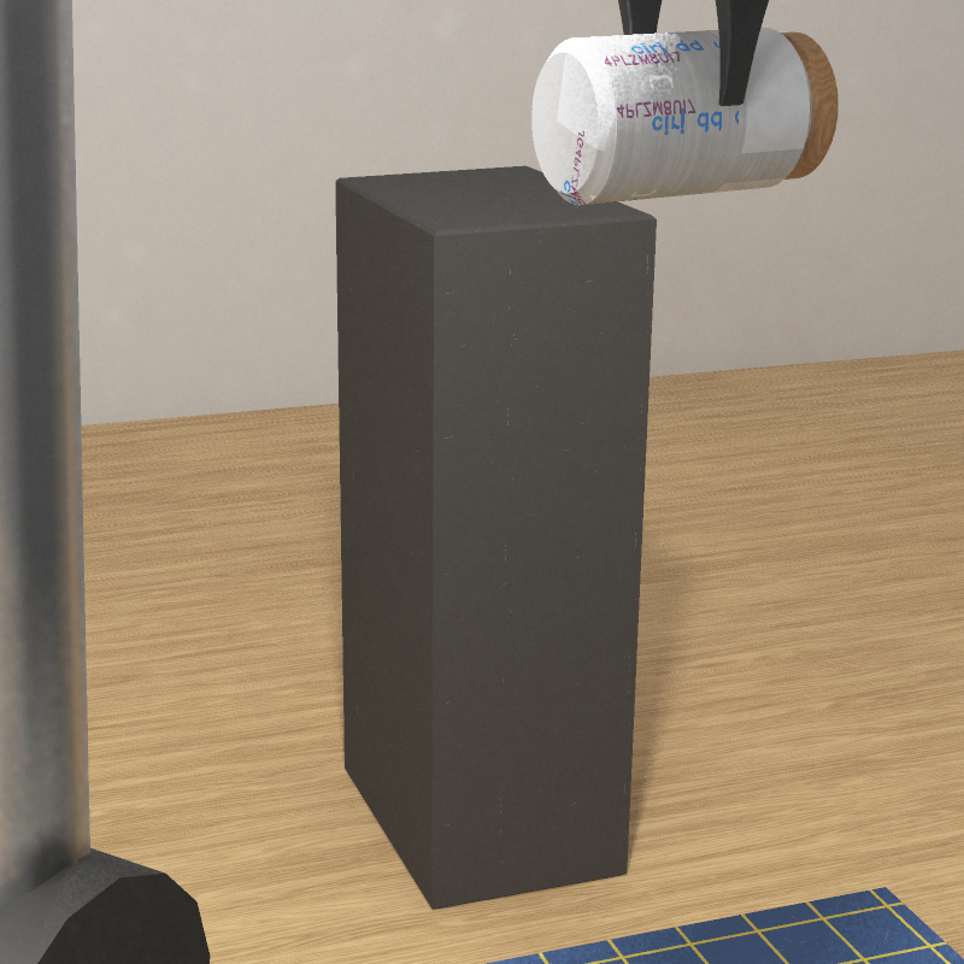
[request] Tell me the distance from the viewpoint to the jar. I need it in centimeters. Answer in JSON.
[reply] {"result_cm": 79.8}
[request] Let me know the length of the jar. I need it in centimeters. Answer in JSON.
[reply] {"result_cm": 14.5}
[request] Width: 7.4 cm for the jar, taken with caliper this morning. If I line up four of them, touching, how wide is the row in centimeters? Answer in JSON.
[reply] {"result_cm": 29.6}
